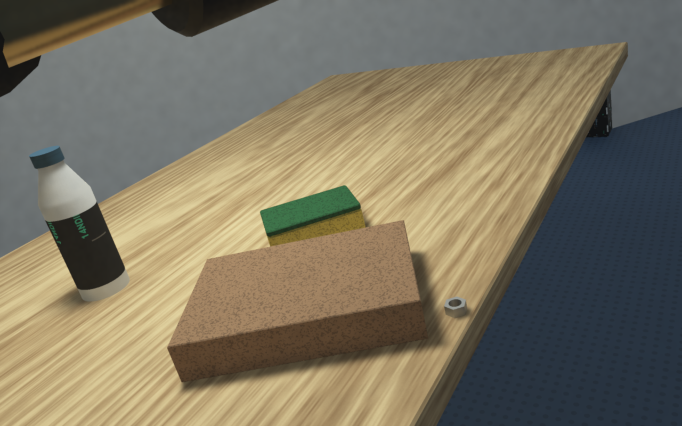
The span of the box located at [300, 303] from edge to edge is 0.198 m.
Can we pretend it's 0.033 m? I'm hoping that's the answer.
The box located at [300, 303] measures 0.198 m across.
